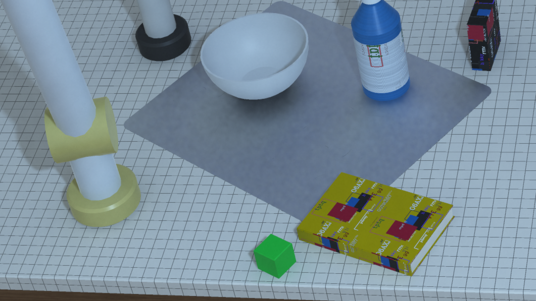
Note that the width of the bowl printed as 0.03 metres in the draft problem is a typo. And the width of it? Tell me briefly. For the bowl, the width is 0.16 metres.
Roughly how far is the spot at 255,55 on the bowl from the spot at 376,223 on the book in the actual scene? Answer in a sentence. The distance from the spot at 255,55 on the bowl to the spot at 376,223 on the book is 0.44 metres.
